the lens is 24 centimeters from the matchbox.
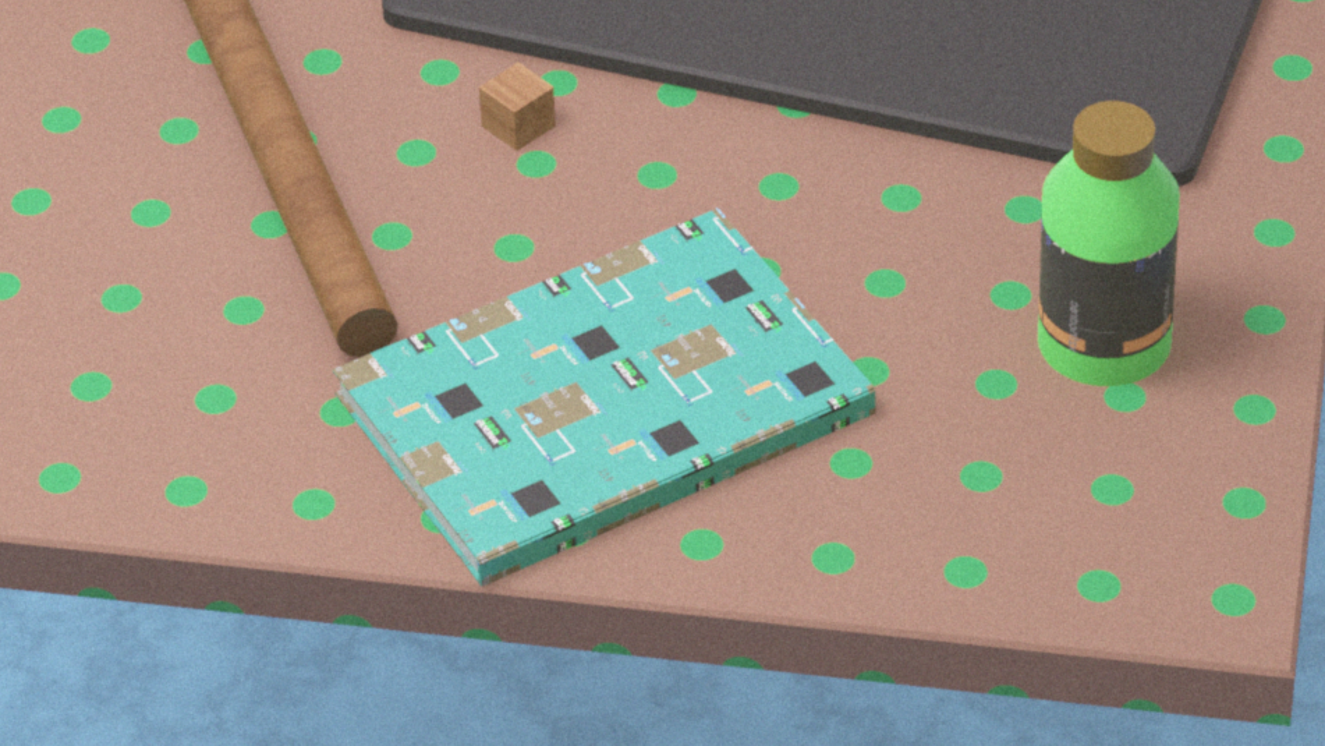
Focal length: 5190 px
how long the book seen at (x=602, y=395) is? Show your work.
Depth ≈ 196.7 cm
Edges: (402, 480), (801, 304)
Size in the image = sqrt((801 - 402)^2 + (480 - 304)^2) = 436 px
Physical size = depth * size in the image / focal length = 196.7 * 436 / 5190 = 16.5 cm
